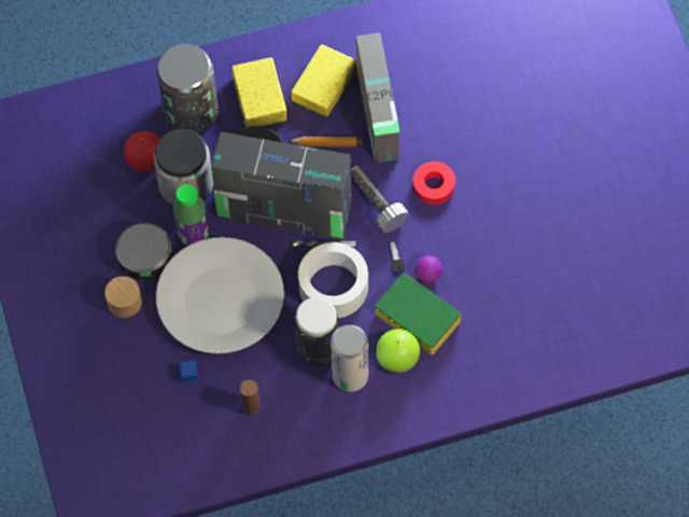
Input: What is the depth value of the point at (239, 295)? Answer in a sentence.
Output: The camera sees the point at (239, 295) at a depth of 3.51 meters.
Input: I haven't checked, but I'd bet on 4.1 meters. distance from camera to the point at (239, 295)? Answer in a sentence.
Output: The camera is separated from the point at (239, 295) by 3.51 meters.
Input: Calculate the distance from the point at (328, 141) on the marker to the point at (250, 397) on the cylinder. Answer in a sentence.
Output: The straight-line distance between the point at (328, 141) on the marker and the point at (250, 397) on the cylinder is 0.47 meters.
